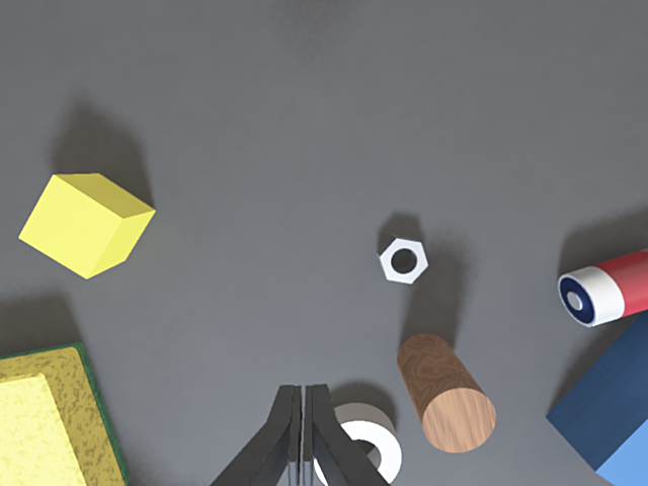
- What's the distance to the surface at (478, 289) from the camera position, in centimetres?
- 23.7 cm.
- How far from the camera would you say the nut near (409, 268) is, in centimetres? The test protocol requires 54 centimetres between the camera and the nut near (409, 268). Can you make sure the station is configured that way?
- 22.5 cm.
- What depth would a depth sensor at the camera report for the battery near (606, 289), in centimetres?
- 20.7 cm.
